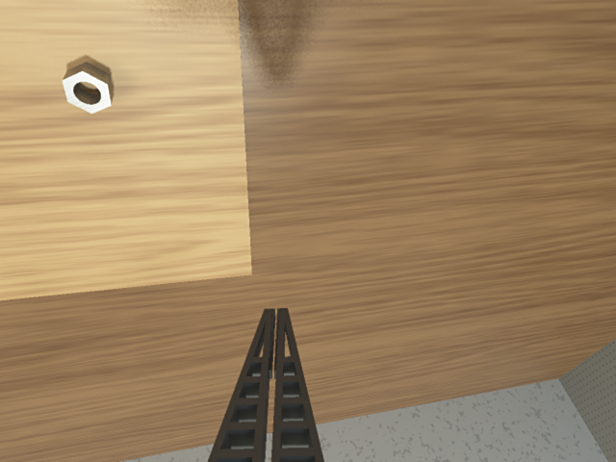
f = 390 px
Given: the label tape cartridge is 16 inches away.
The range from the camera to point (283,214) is 12 inches.
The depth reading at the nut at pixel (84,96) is 8 inches.
